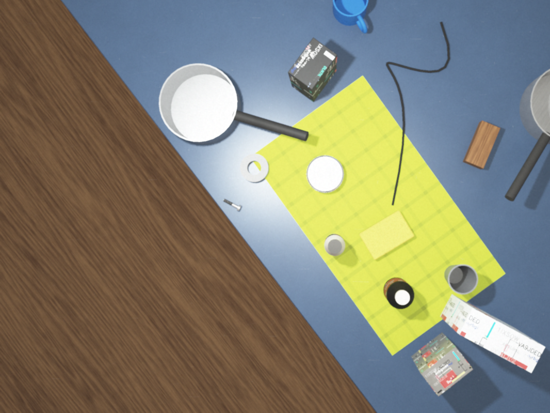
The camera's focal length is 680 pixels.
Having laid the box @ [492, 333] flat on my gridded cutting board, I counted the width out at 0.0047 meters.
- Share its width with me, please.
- Roughly 0.06 meters. The 0.0047 meters figure must have the wrong number or unit.
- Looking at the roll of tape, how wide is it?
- approximately 0.06 meters
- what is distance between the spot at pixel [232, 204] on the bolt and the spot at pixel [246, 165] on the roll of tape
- approximately 0.1 meters
